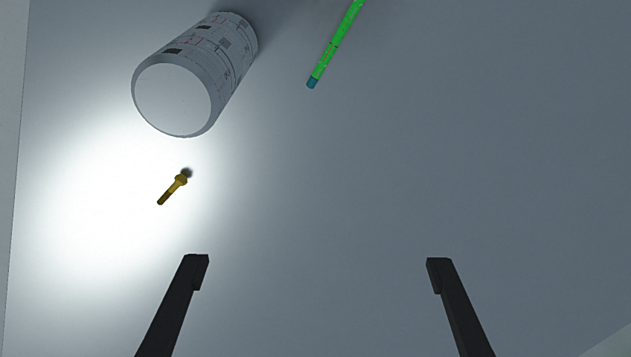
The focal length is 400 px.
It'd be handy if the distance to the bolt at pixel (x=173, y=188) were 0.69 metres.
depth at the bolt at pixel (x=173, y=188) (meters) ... 0.422
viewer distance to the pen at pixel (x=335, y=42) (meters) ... 0.332
